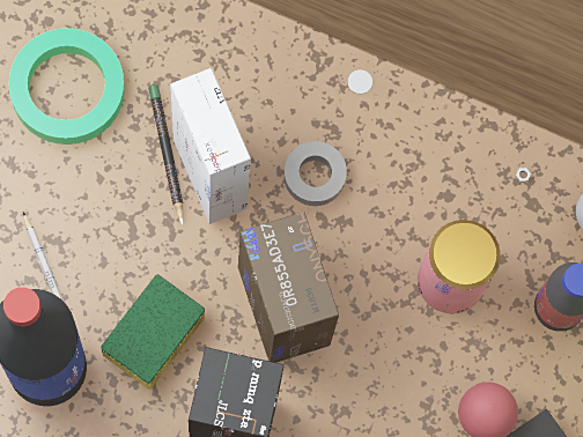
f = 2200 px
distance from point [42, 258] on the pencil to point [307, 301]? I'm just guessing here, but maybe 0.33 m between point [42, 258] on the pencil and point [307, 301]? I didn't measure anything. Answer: 0.3 m.
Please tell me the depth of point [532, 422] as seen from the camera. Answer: 2.09 m.
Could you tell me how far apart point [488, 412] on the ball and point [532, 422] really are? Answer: 0.06 m.
